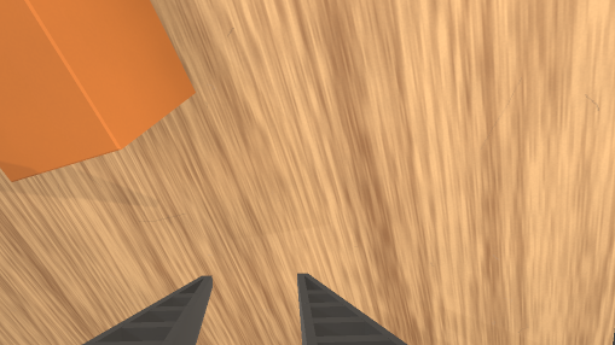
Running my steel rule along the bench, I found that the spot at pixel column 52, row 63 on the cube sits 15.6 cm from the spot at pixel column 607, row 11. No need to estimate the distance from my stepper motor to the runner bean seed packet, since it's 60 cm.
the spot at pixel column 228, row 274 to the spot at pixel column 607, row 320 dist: 17.5 cm
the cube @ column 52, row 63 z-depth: 9.2 cm
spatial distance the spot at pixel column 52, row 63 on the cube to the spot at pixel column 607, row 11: 15.6 cm
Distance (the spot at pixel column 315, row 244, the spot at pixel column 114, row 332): 10.5 cm
